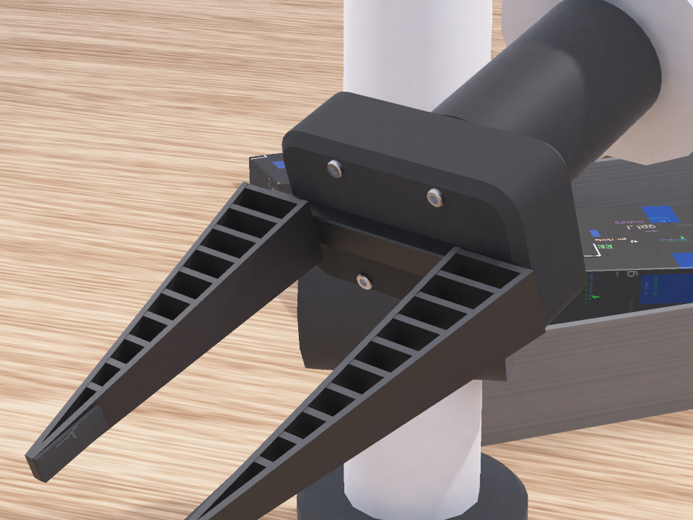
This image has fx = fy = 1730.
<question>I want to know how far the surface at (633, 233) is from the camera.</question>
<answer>129.1 cm</answer>
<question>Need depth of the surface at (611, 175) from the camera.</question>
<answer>142 cm</answer>
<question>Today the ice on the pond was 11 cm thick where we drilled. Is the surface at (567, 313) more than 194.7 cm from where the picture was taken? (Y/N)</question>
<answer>N</answer>
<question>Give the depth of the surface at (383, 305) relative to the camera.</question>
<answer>89.5 cm</answer>
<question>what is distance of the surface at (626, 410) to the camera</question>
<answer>113.9 cm</answer>
